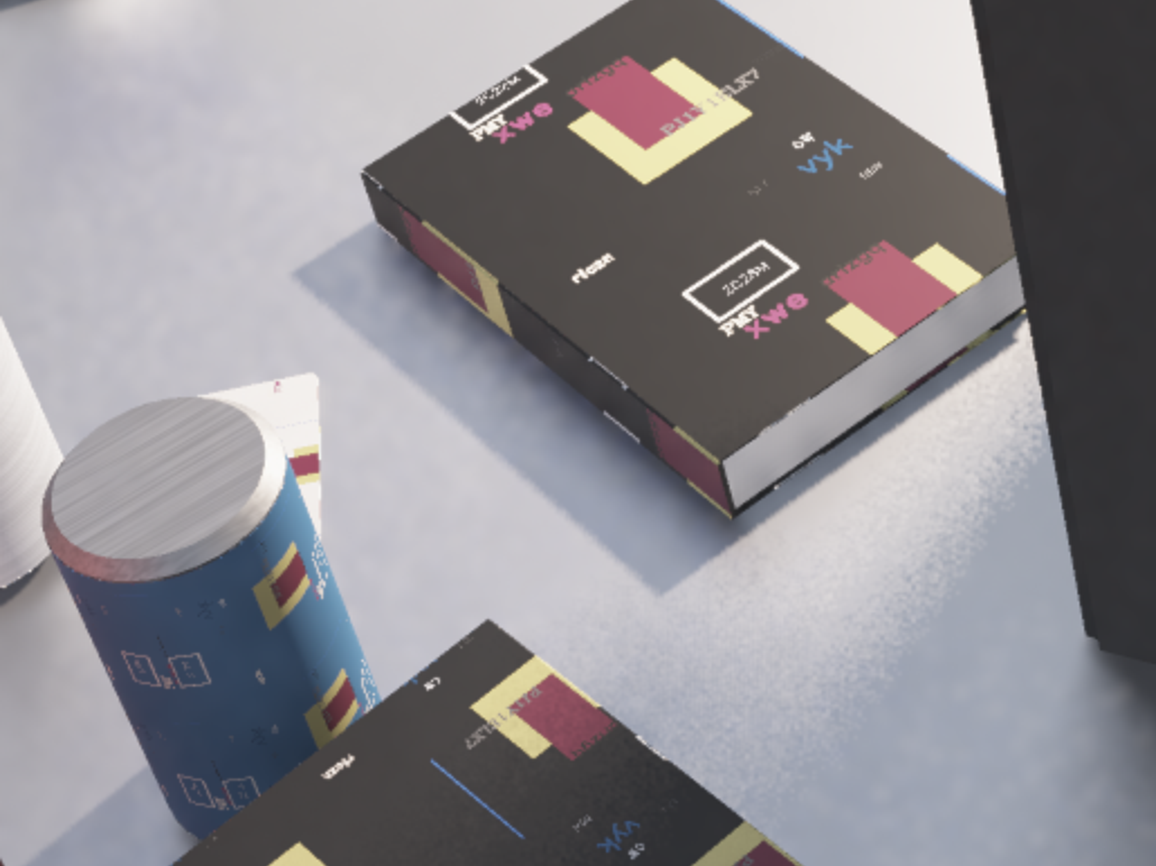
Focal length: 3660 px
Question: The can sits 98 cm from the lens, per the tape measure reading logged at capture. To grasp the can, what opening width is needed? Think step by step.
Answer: Depth ≈ 98.0 cm, as given
Endpoints: (98, 655), (323, 552)
Apparent size = sqrt((323 - 98)^2 + (655 - 552)^2) = 247 px
Real size = depth * apparent size / focal length = 98.0 * 247 / 3660 = 6.6 cm
